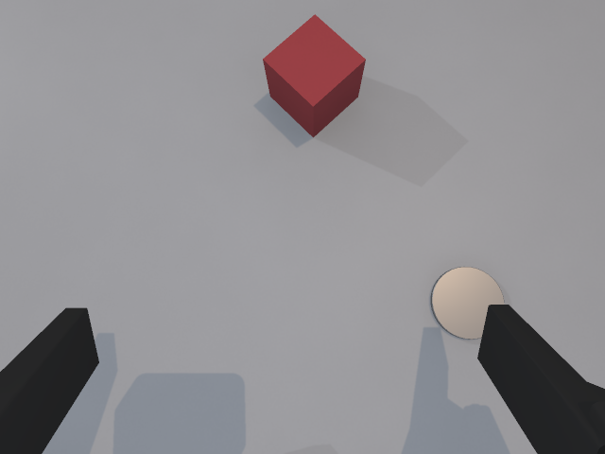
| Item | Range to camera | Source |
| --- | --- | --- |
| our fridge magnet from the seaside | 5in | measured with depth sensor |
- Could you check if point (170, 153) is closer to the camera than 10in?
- yes
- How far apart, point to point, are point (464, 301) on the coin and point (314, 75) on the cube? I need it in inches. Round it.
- They're about 3in apart.
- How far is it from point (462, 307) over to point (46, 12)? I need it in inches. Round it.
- Estimated: 8in.
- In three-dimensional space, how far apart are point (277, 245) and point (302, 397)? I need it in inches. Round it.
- Roughly 2in.
